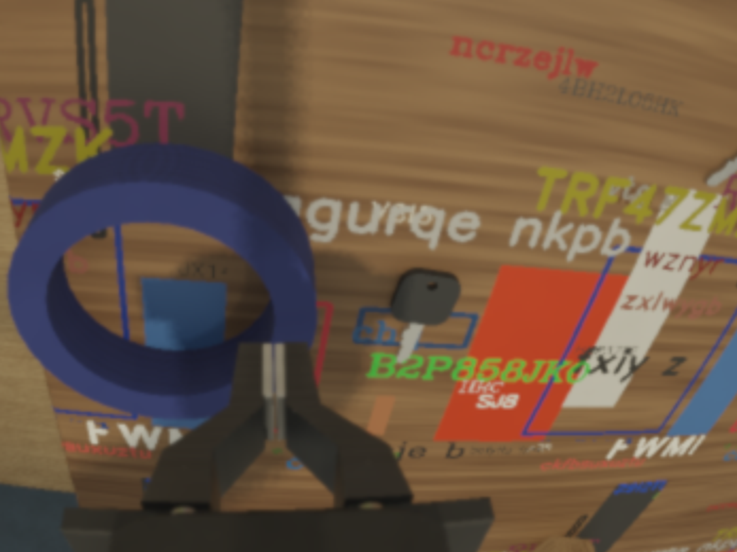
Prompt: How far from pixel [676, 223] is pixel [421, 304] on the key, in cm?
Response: 10.4 cm.

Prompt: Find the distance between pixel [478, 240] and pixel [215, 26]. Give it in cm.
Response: 11.4 cm.

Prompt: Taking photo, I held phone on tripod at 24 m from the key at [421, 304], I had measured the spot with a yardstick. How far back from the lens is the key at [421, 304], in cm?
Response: Roughly 23.8 cm. The 24 m figure must have the wrong number or unit.

